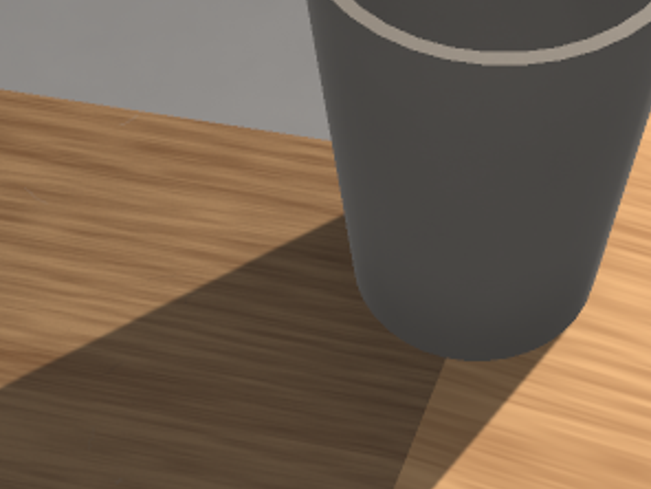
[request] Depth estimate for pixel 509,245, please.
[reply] 19.1 in.
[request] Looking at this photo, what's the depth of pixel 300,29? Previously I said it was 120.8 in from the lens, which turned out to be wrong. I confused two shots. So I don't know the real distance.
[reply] 67 in.
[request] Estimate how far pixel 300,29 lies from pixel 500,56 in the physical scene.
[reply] 50.2 in.
